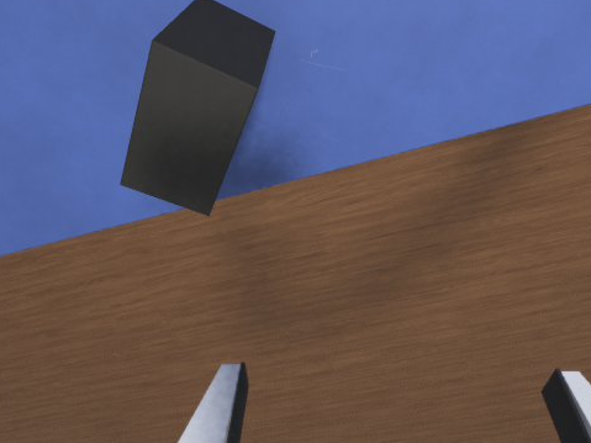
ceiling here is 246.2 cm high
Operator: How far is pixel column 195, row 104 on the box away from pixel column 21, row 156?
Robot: 19.2 cm.
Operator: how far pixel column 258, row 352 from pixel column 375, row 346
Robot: 45.5 cm.
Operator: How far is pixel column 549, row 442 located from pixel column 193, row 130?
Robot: 256.8 cm.
